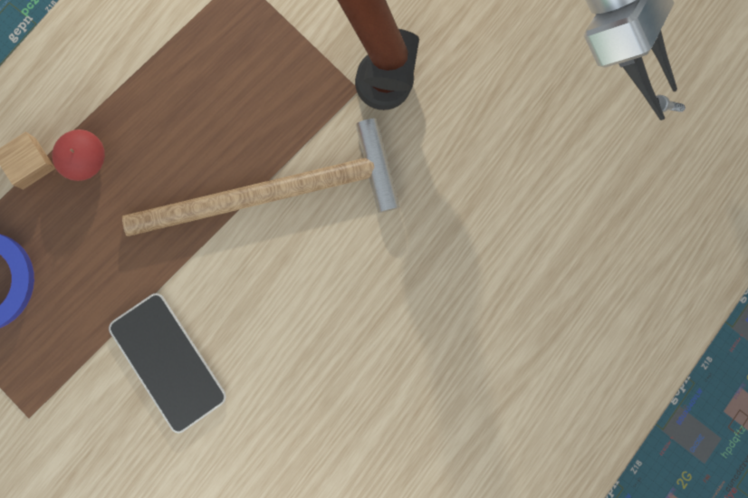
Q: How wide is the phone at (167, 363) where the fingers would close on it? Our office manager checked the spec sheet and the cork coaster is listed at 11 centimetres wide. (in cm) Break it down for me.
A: Distance from the camera ~ 111.0 cm
Opposite edges: (140, 380), (194, 345)
Size in pixels = sqrt((194 - 140)**2 + (380 - 345)**2) = 64 px
Focal length ~ 970 px
Real size = distance from the camera * size in pixels / focal length = 111.0 * 64 / 970 = 7.3 cm
